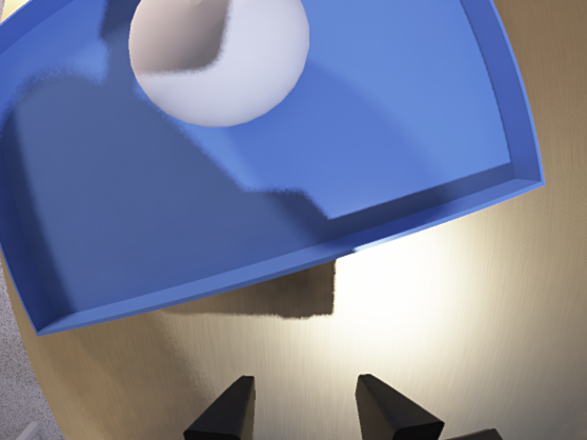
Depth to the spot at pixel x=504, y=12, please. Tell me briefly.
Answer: Around 13.5 cm.
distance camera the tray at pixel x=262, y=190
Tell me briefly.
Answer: Maybe 14.7 cm.
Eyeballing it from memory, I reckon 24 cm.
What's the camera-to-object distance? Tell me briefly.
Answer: The tray at pixel x=262, y=190 sits about 14.7 cm away.
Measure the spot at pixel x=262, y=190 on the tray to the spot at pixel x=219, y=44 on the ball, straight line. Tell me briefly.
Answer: Approximately 7.8 cm.
